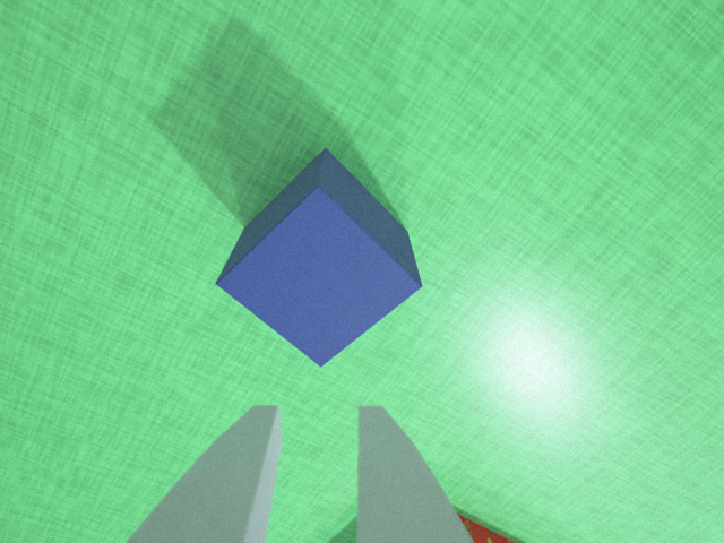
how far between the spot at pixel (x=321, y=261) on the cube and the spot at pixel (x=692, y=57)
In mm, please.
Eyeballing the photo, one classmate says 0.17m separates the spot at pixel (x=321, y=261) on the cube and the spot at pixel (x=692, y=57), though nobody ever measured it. approx. 173 mm
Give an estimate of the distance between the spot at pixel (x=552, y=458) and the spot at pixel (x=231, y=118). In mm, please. approx. 274 mm
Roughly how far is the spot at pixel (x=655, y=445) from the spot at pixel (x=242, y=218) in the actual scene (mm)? approx. 285 mm
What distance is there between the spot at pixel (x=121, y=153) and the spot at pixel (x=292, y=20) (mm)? approx. 93 mm
